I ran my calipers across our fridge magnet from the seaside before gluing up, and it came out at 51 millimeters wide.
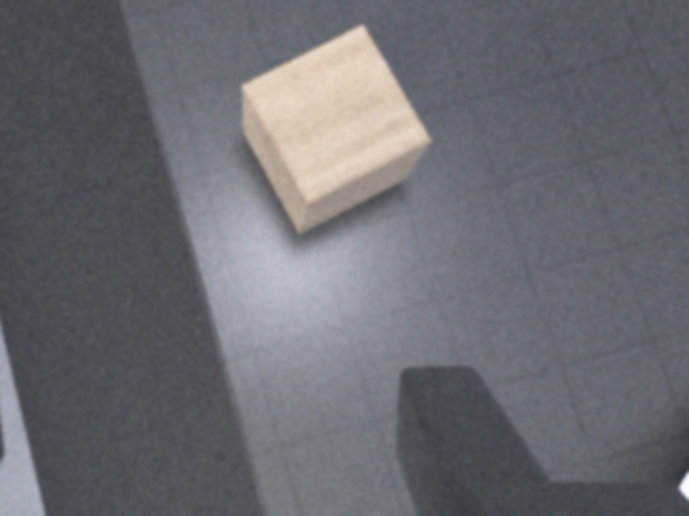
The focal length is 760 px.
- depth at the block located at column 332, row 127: 243 millimeters
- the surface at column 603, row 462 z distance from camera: 278 millimeters
